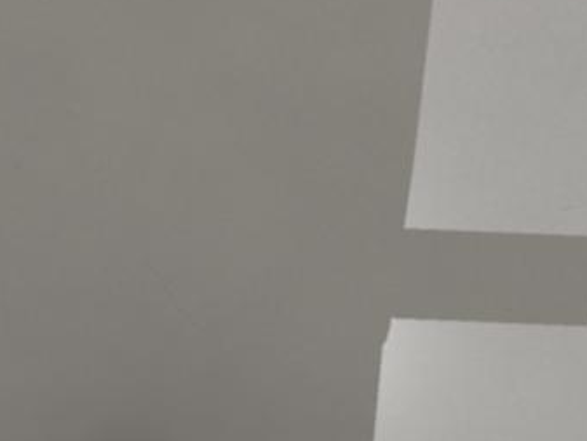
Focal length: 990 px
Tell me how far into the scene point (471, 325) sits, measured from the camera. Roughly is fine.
approximately 0.14 metres
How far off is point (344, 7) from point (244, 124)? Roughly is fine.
approximately 0.02 metres
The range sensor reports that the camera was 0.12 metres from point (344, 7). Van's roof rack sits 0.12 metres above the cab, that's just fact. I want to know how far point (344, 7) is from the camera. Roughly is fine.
0.12 metres
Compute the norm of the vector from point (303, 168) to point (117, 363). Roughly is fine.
approximately 0.04 metres
